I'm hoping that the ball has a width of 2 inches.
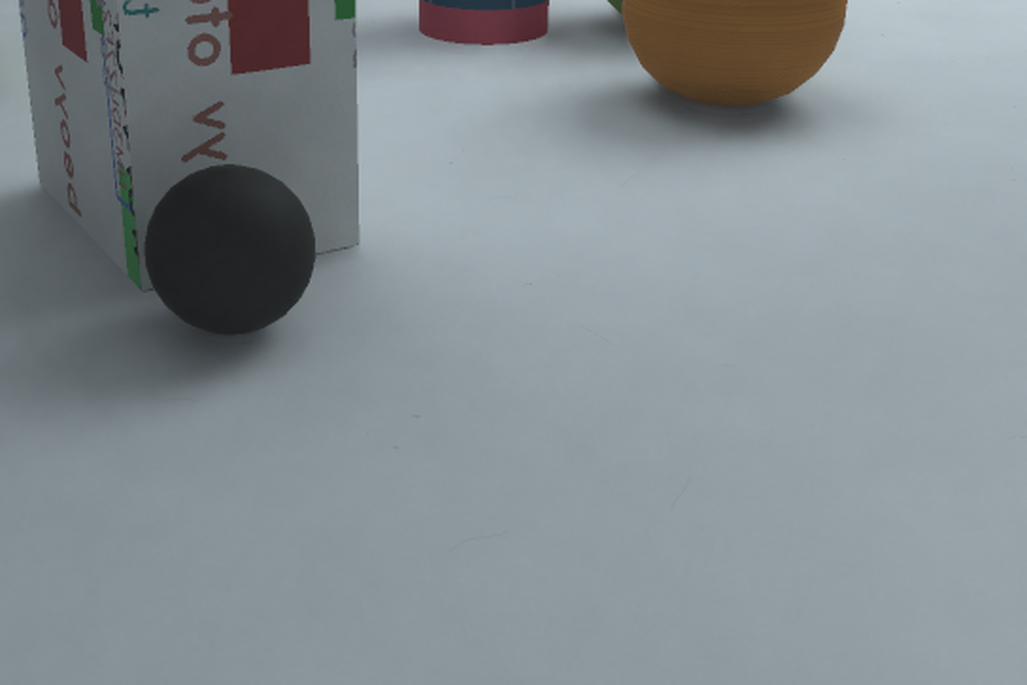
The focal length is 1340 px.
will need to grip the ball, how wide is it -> ~1.5 inches
